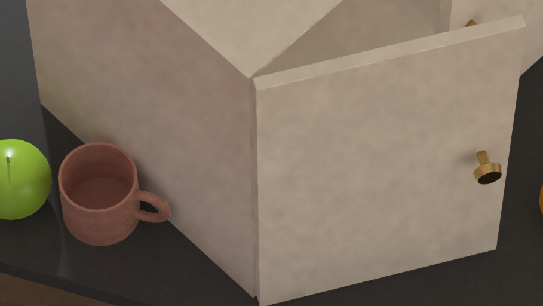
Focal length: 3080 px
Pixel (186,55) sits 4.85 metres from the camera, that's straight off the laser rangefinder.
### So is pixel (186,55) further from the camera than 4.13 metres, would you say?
Yes.

